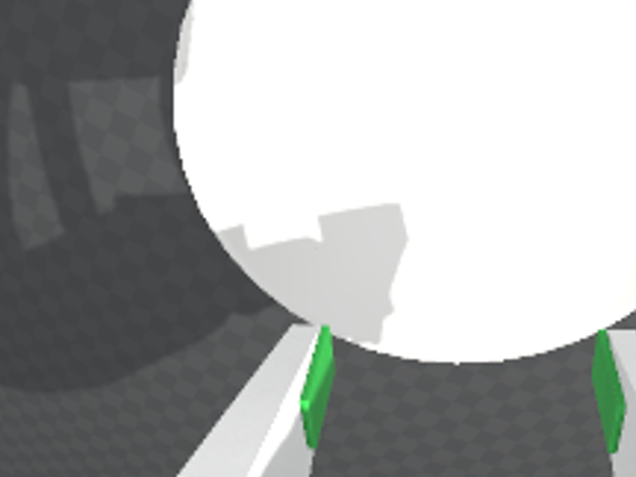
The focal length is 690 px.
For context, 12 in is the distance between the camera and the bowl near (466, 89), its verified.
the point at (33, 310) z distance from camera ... 17 in
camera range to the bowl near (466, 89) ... 12 in
